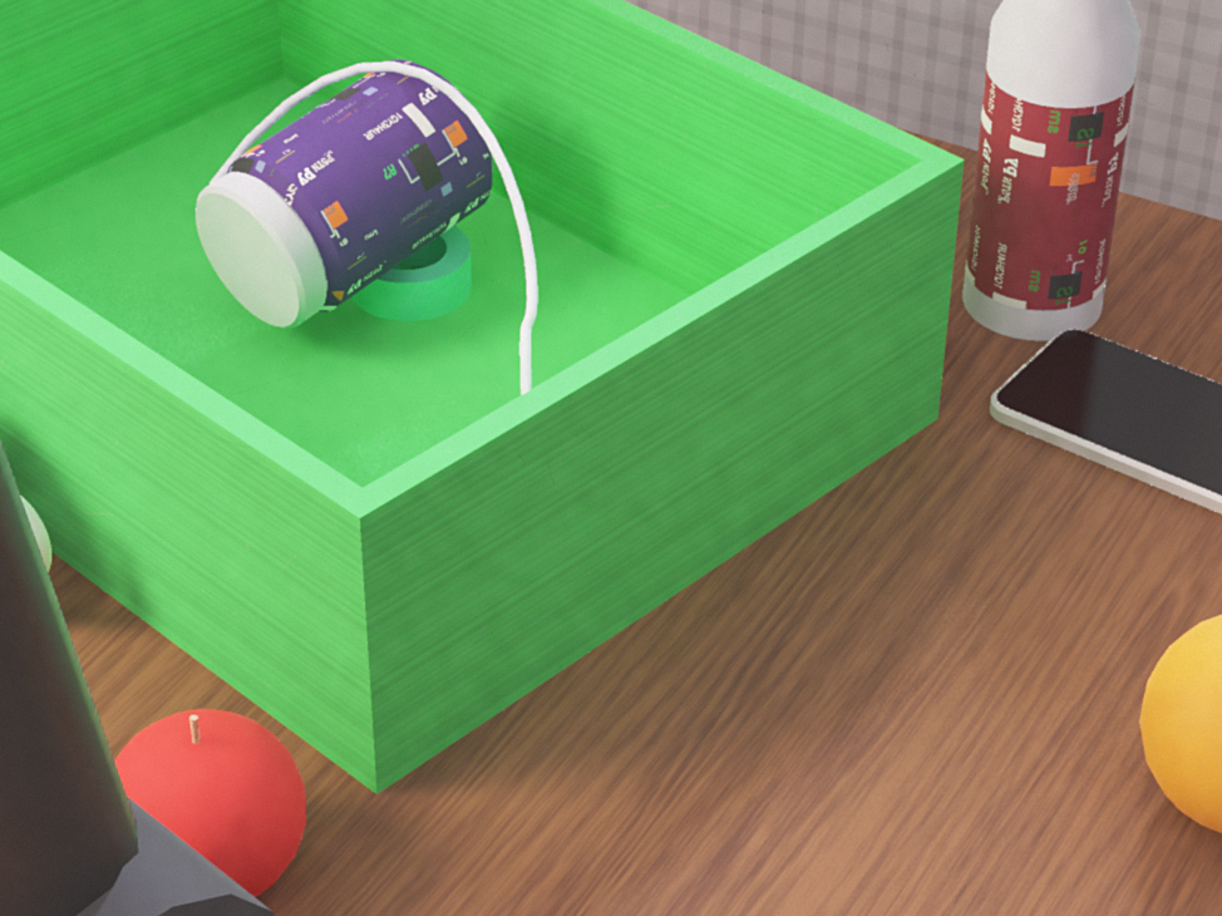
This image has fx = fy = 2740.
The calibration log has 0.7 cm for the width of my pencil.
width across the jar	7 cm
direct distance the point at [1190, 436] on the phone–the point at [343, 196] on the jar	34.5 cm
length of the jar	11.9 cm
